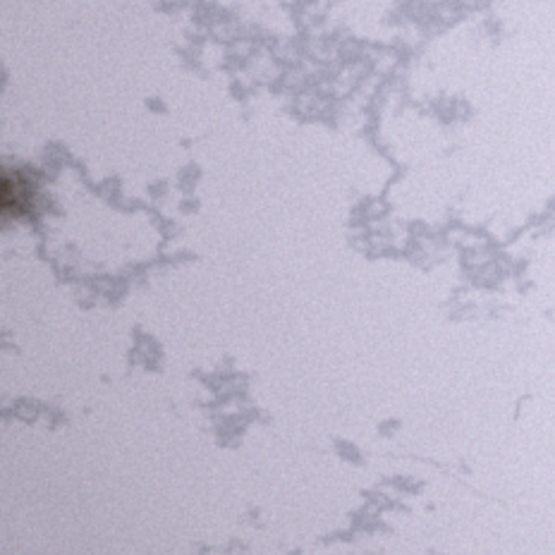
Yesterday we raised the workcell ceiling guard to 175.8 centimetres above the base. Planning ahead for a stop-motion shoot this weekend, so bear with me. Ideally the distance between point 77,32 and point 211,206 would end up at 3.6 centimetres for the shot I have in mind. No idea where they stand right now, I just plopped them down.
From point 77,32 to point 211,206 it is 4 centimetres.
